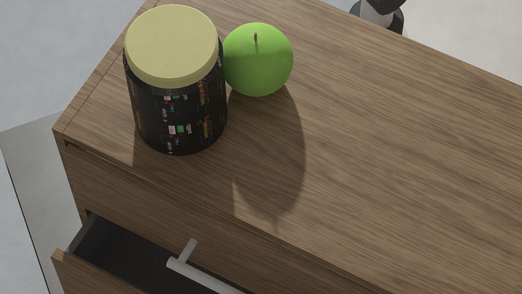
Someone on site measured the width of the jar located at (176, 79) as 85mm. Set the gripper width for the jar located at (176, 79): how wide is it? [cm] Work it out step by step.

Actual span ~ 8.5 cm (from the question)
No estimate is needed, so the answer is 8.5 cm.
